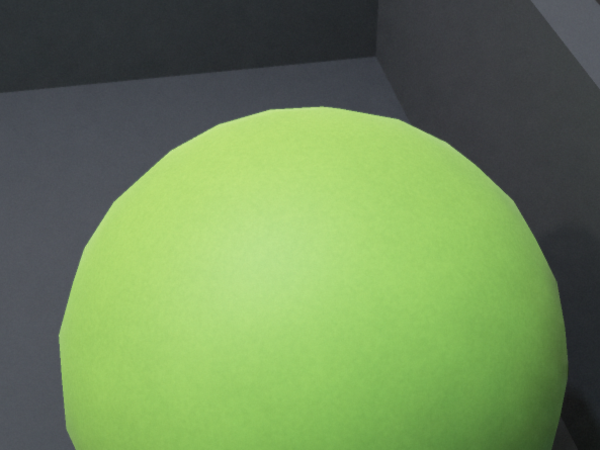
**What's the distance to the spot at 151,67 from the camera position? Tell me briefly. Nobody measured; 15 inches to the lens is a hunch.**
The spot at 151,67 sits 13.6 inches from the camera.

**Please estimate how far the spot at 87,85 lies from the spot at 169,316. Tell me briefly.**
The Euclidean distance from the spot at 87,85 to the spot at 169,316 measures 7.6 inches.

